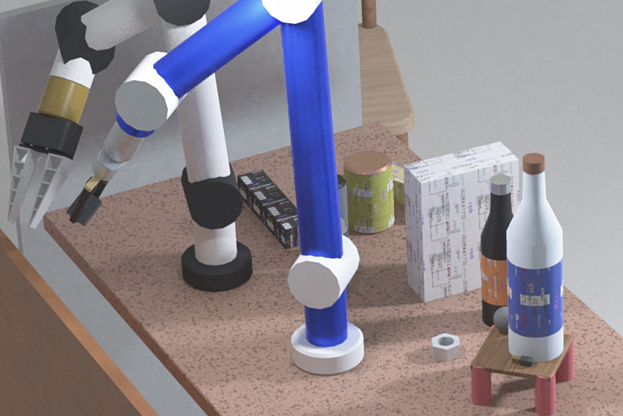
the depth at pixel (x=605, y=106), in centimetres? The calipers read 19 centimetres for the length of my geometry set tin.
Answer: Roughly 679 centimetres.
